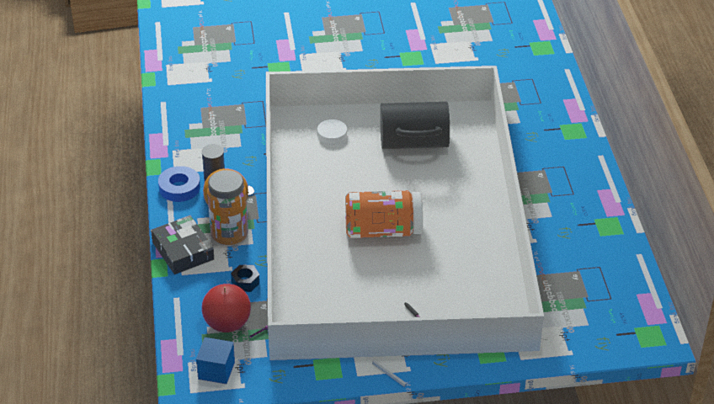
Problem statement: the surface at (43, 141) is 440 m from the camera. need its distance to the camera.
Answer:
About 3.62 m, going by the photo. Is 440 m a typo?
